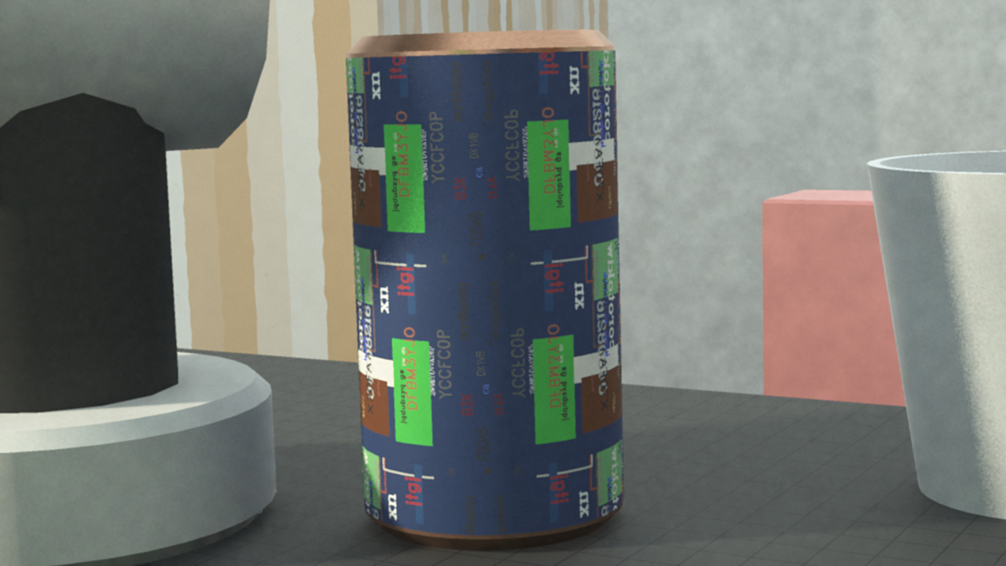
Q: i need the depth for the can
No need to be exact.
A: approximately 0.38 meters
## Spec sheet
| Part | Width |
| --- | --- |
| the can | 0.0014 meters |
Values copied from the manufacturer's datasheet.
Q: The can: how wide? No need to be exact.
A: Roughly 0.06 meters. The 0.0014 meters figure must have the wrong number or unit.
